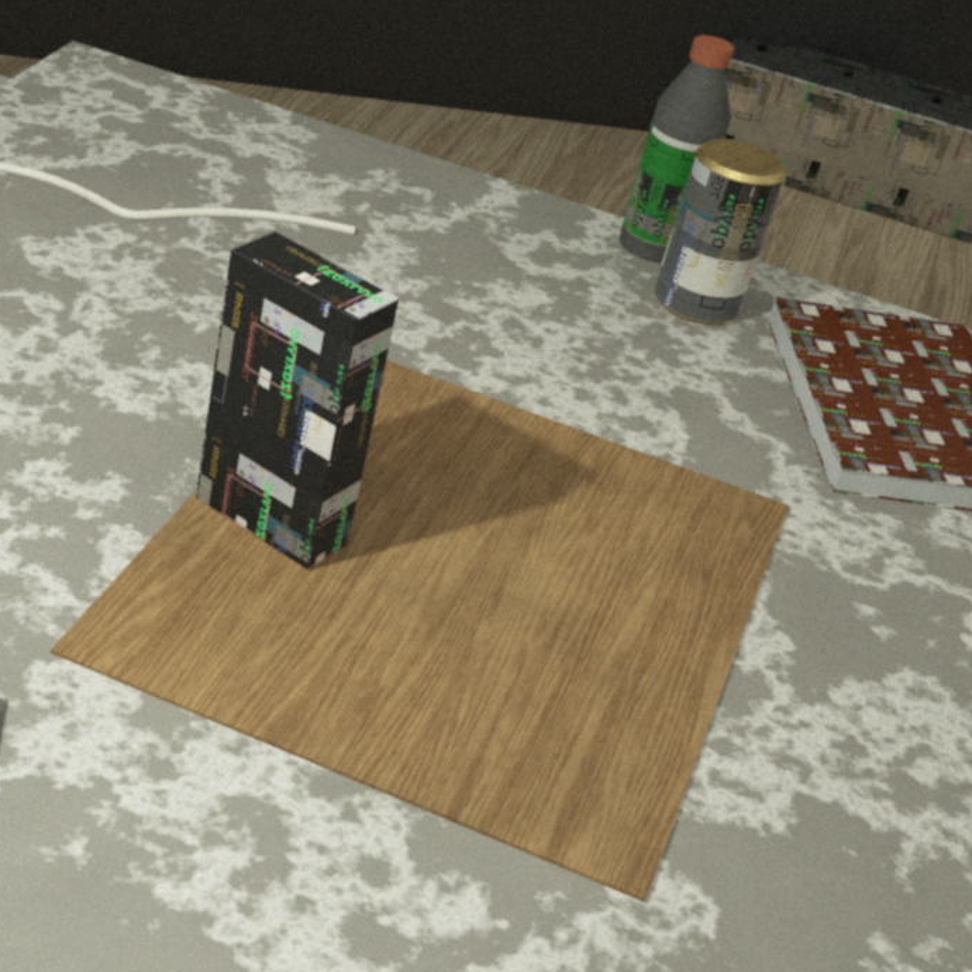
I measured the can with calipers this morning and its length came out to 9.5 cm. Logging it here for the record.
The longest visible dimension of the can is 9.5 cm.
